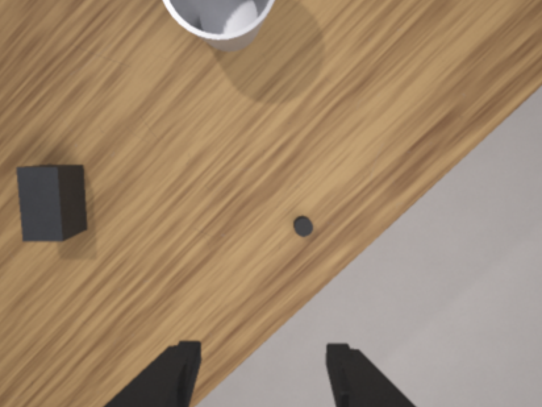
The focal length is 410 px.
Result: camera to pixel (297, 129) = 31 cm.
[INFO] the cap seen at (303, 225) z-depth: 30.8 cm
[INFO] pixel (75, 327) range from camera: 32.7 cm
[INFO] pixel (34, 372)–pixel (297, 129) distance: 28.8 cm
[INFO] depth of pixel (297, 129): 31 cm
